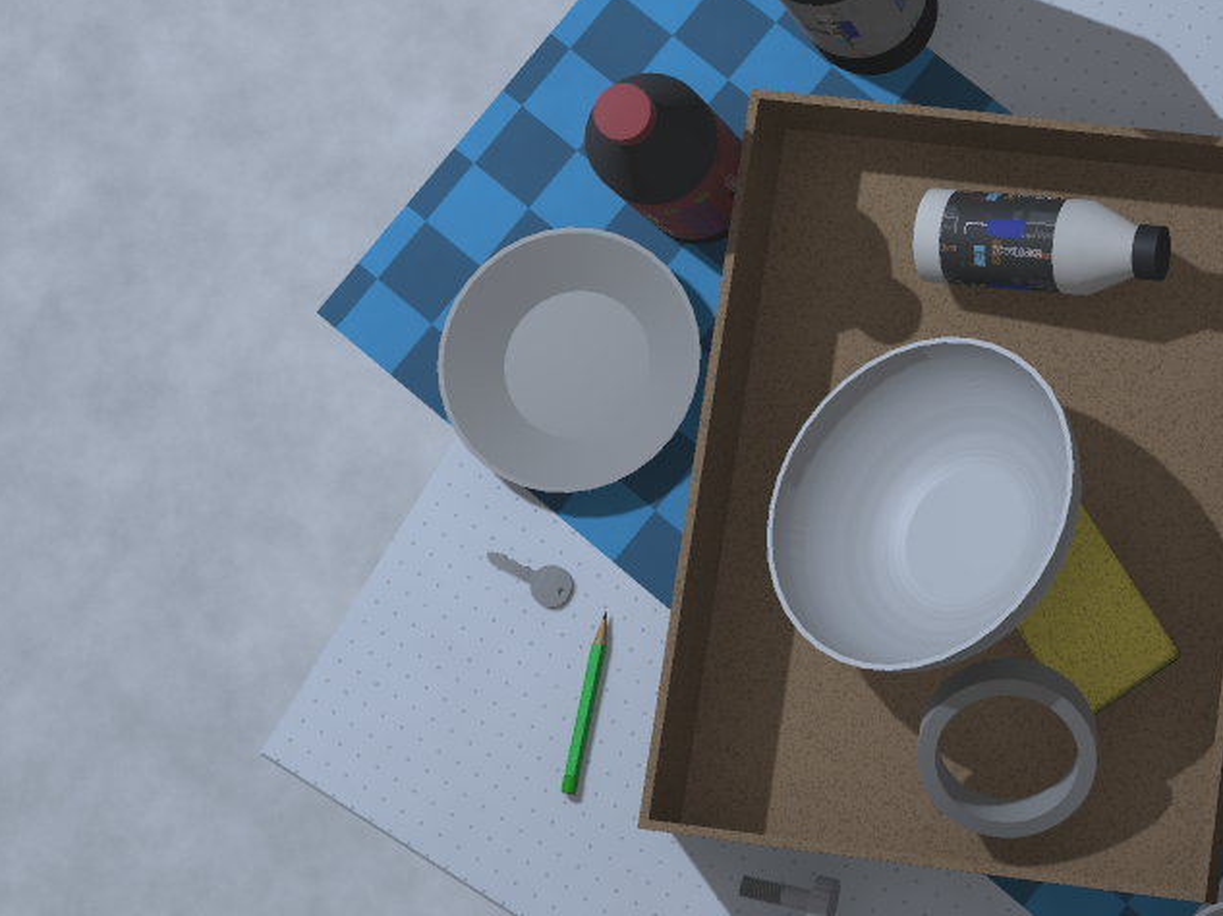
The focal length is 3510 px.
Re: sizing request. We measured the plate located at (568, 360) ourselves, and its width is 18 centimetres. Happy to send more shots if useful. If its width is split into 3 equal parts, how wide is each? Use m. 0.06 m
